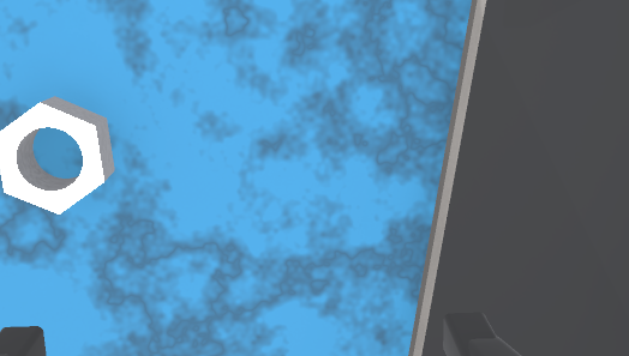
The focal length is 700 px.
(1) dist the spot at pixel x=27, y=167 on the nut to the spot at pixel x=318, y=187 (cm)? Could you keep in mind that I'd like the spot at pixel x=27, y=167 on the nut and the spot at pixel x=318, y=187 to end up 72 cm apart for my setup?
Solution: About 7.9cm.
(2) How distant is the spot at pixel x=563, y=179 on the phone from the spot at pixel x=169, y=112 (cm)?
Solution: About 11.1cm.
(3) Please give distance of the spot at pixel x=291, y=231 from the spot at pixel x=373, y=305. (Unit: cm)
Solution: About 3.4cm.
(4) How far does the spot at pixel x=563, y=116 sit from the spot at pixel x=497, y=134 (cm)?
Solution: About 1.9cm.
